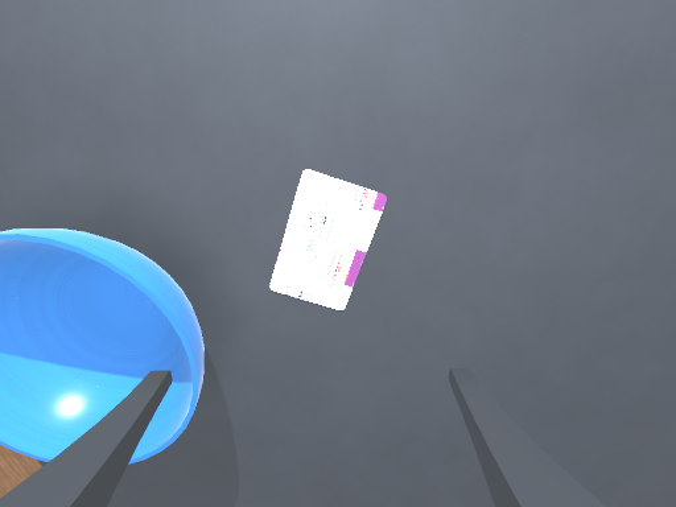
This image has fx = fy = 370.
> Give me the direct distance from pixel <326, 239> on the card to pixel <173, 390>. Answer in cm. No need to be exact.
Estimated: 15 centimeters.
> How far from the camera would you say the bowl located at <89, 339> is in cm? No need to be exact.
It's about 26 centimeters away.
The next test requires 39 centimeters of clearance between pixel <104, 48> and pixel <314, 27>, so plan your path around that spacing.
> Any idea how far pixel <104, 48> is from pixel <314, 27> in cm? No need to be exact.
Roughly 11 centimeters in a straight line.
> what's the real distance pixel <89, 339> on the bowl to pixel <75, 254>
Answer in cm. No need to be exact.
I'd say 7 centimeters.
